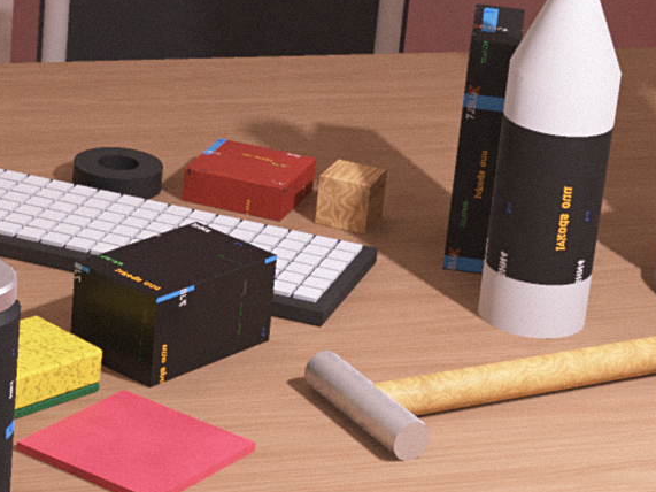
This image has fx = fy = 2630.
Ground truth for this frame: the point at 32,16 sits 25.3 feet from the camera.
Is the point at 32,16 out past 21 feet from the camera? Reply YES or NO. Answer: YES.
